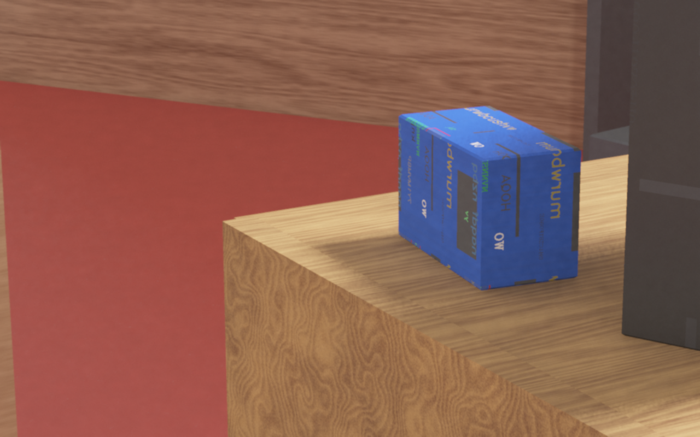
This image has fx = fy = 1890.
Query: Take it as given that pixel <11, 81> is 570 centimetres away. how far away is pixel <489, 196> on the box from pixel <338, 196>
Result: It comes to 382.1 centimetres.
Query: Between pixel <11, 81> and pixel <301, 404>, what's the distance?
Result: It comes to 513.3 centimetres.
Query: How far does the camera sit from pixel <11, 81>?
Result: Depth: 570 centimetres.
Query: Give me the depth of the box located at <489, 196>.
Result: The camera is 63.7 centimetres from the box located at <489, 196>.
